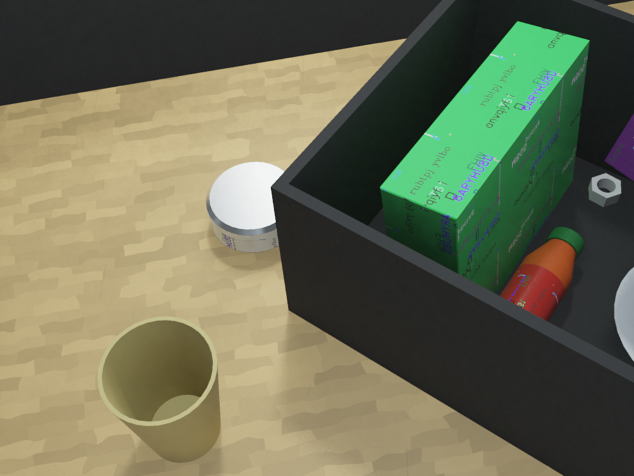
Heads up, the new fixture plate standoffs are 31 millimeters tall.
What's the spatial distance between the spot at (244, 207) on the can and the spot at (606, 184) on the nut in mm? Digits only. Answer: 336
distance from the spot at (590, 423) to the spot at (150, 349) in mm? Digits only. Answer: 314
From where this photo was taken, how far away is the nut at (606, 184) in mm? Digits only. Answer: 756
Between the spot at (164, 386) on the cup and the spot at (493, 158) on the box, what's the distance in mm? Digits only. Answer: 308
